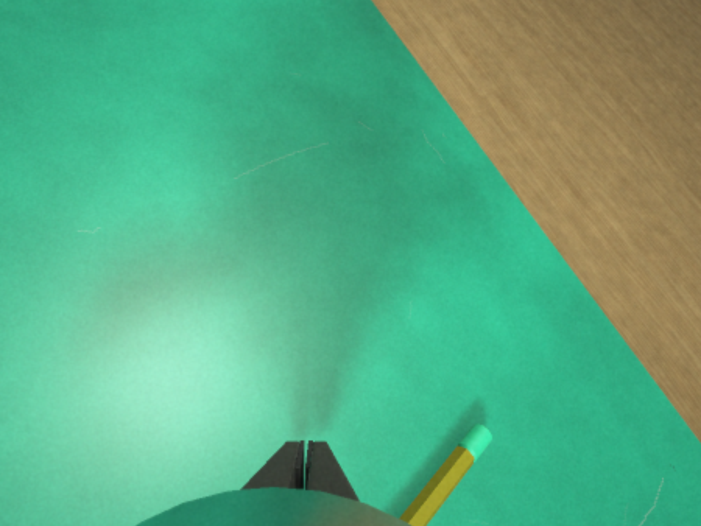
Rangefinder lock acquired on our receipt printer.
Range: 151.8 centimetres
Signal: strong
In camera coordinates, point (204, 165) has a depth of 19 centimetres.
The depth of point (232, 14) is 23.7 centimetres.
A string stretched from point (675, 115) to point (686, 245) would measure 71.9 centimetres.
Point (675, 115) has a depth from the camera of 209.9 centimetres.
